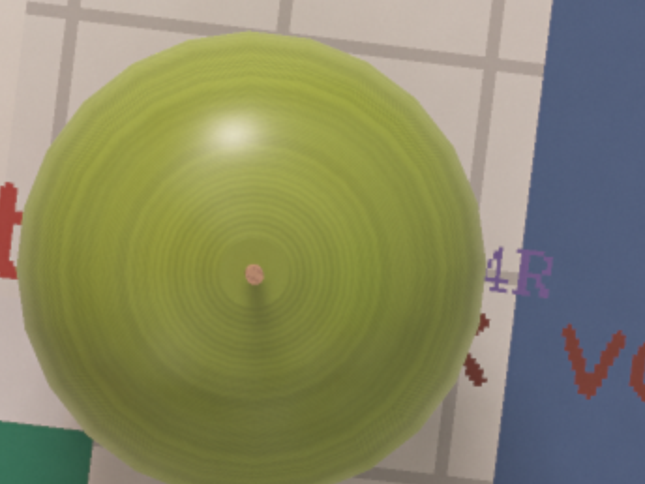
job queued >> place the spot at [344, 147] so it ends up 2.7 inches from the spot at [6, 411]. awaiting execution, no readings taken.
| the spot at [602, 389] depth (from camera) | 42.7 inches |
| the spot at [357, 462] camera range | 40.9 inches |
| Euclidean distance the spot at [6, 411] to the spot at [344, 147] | 3.4 inches |
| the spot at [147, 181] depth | 40.3 inches |
